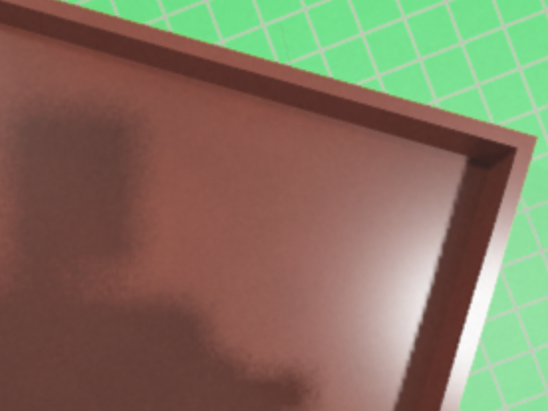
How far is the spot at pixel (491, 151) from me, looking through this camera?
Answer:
20.2 centimetres
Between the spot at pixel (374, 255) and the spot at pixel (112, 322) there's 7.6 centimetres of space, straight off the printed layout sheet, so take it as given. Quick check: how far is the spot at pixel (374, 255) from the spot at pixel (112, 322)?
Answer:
7.6 centimetres
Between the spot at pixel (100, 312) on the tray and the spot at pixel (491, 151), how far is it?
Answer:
11.5 centimetres
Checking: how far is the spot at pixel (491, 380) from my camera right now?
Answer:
19.8 centimetres
